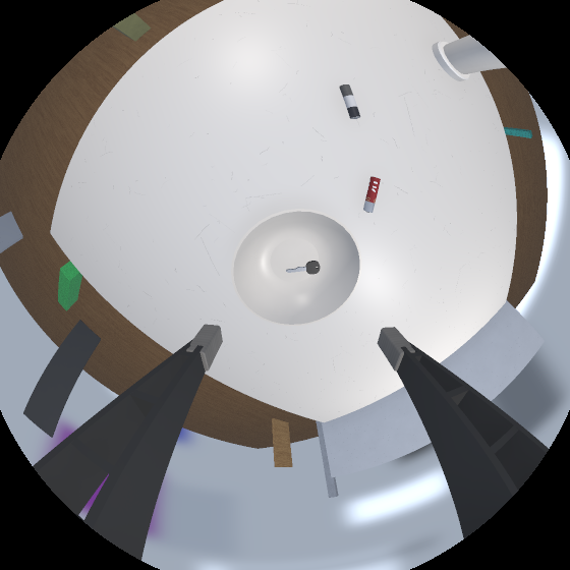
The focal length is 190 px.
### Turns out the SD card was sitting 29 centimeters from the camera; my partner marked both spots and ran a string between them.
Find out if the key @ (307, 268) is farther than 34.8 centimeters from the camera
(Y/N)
N.

